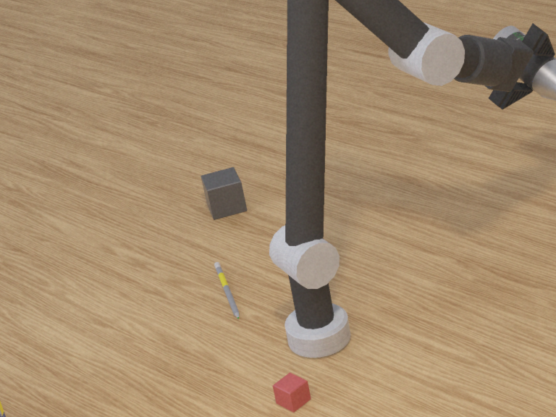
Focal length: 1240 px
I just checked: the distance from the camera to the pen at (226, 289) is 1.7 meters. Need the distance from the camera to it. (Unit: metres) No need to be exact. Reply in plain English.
1.7 meters.
